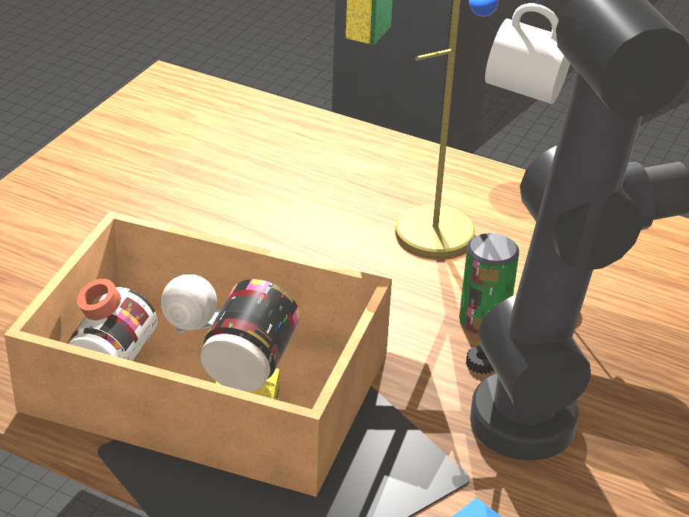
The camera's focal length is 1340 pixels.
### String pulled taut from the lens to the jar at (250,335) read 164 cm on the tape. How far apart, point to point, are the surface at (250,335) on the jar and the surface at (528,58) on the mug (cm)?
55 cm

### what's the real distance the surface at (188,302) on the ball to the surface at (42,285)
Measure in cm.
34 cm

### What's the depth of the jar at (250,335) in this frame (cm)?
164 cm

